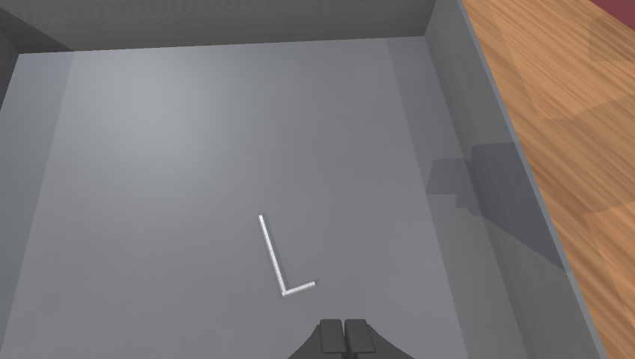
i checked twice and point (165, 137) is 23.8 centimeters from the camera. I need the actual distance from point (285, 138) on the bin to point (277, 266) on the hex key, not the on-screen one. 7.8 centimeters
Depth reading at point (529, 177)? Depth: 17.8 centimeters.
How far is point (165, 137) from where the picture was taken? Depth: 23.8 centimeters.
